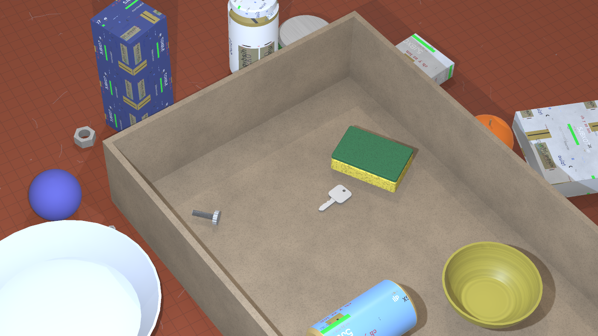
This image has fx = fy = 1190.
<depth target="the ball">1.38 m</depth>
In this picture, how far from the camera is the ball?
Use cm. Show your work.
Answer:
Depth = 138.0 cm (your figure)
Answer: 138.0 cm
